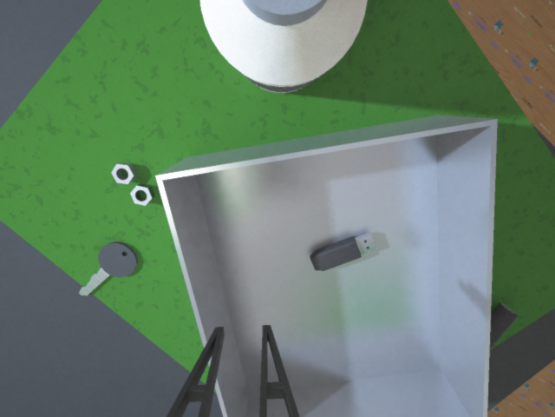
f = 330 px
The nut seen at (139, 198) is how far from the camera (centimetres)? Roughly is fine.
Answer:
23 cm.
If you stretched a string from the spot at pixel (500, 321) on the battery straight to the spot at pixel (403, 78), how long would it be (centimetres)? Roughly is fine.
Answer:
19 cm.
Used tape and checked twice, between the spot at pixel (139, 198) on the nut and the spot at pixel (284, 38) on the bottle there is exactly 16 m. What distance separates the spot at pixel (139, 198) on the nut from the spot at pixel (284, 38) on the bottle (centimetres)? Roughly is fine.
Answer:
Roughly 16 cm. The 16 m figure must have the wrong number or unit.
